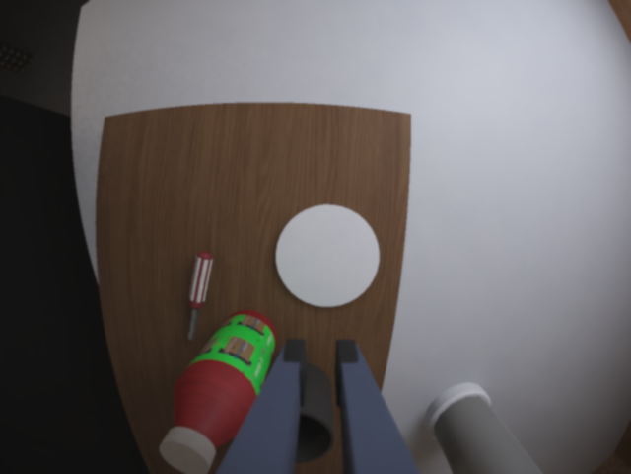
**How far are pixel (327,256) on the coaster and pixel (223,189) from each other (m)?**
0.121 meters

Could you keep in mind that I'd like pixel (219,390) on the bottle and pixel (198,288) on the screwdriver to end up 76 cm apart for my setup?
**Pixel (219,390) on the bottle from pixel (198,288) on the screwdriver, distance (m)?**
I'd say 0.131 meters.

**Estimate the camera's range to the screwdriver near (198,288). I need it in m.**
0.258 meters.

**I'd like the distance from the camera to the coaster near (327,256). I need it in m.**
Approximately 0.264 meters.

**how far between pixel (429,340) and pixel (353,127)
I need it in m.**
Roughly 0.237 meters.

